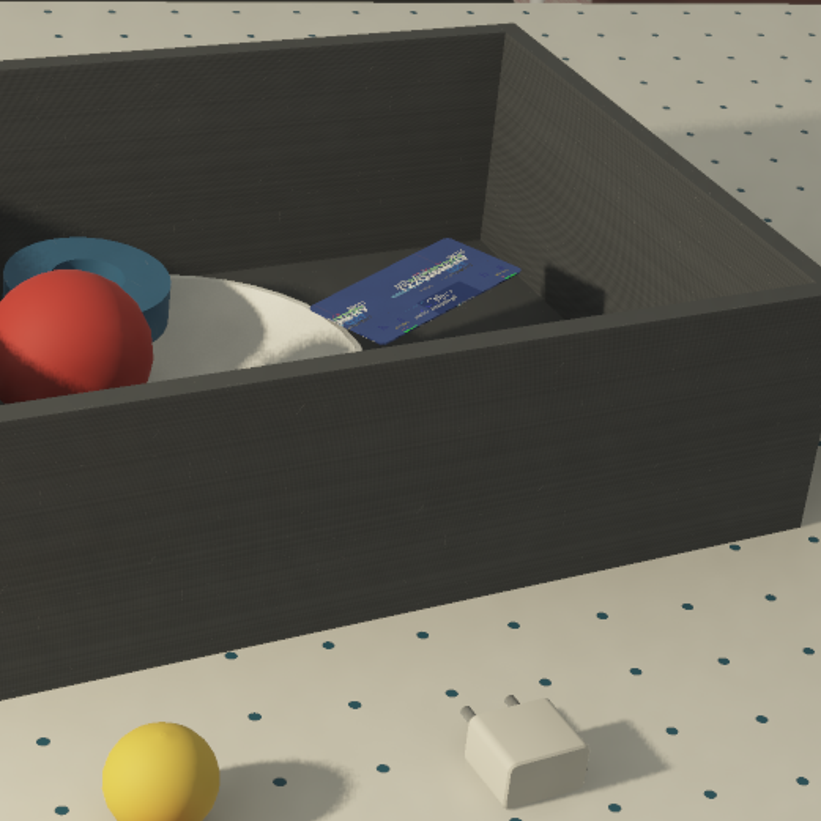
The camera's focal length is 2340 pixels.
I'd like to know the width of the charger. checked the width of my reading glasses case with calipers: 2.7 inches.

1.7 inches

